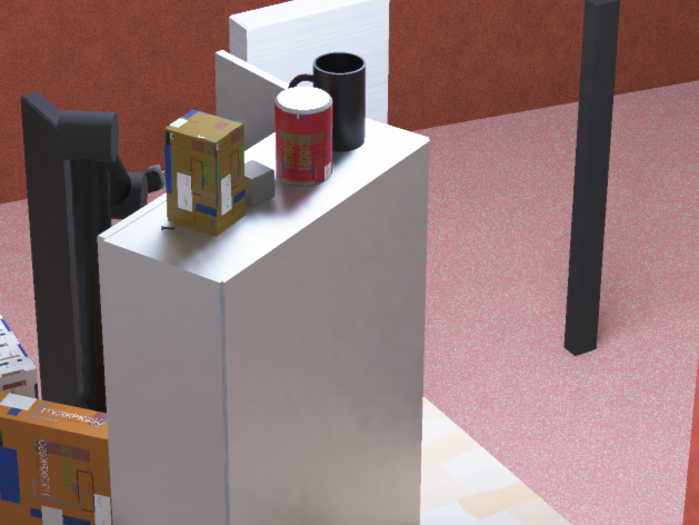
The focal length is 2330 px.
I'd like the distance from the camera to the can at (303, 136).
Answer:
Roughly 2.95 m.
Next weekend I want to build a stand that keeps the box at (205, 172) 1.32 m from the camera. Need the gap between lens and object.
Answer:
Roughly 2.84 m.
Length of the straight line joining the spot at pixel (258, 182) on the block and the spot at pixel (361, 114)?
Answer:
Roughly 0.21 m.
